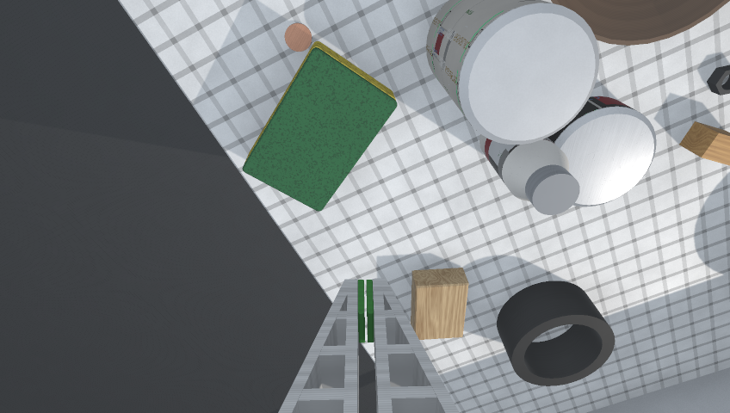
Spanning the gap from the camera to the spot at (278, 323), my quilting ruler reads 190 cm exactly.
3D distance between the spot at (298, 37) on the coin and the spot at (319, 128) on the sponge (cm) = 7.8
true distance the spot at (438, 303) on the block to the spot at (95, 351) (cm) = 197.8
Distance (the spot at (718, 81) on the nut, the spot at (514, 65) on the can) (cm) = 26.8
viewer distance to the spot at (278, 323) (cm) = 190
